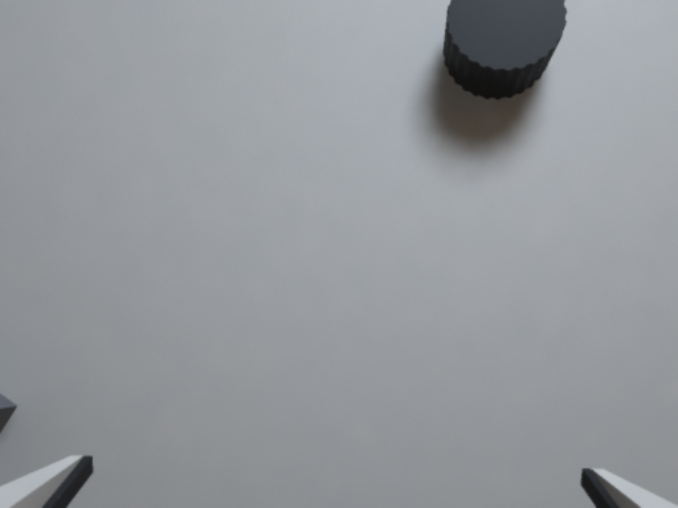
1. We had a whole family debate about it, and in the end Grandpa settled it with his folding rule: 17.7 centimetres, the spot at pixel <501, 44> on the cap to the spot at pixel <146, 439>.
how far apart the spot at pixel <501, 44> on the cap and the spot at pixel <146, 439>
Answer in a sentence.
The segment joining the spot at pixel <501, 44> on the cap and the spot at pixel <146, 439> has a length of 17.7 centimetres.
